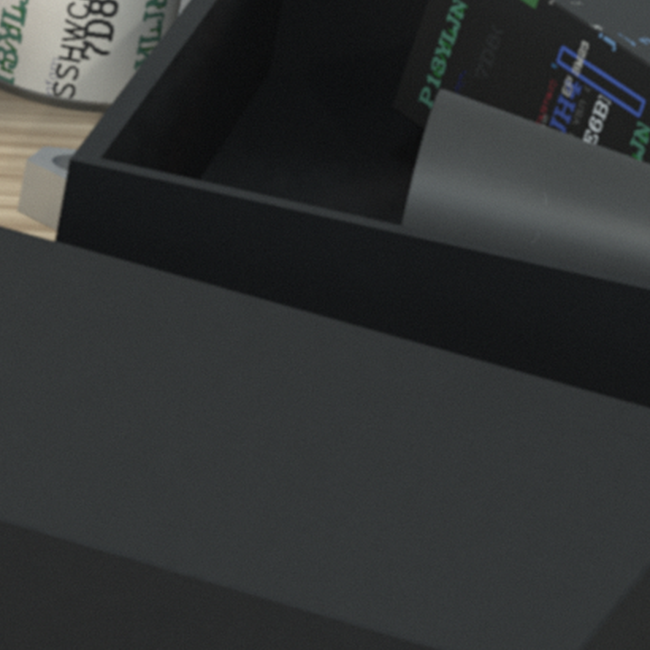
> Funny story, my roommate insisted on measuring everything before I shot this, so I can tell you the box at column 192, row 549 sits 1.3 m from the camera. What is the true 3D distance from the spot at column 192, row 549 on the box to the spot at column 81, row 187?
0.277 m
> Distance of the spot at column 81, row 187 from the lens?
1.554 m
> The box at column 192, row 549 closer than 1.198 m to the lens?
No
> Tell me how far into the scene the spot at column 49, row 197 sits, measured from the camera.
1.768 m
